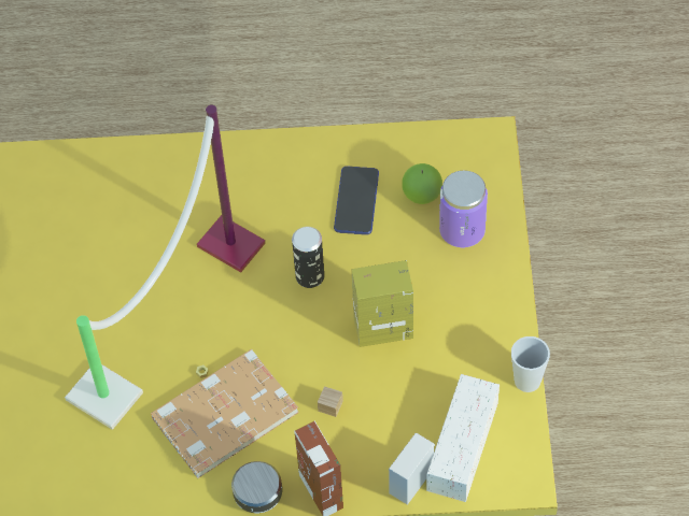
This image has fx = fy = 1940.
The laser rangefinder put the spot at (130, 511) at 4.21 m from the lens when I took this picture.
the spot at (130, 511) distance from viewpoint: 4.21 m
